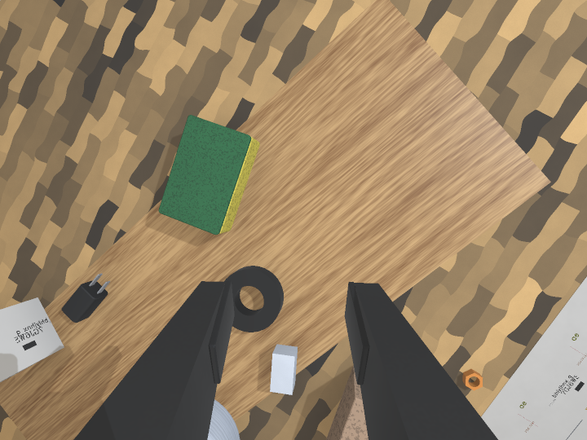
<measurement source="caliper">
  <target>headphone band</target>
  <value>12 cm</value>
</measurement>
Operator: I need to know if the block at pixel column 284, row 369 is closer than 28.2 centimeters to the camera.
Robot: no
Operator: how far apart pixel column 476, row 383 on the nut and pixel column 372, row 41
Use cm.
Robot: around 36.1 centimeters
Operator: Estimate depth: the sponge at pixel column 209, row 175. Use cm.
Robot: around 33.2 centimeters
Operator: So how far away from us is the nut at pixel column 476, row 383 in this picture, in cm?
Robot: around 34.3 centimeters
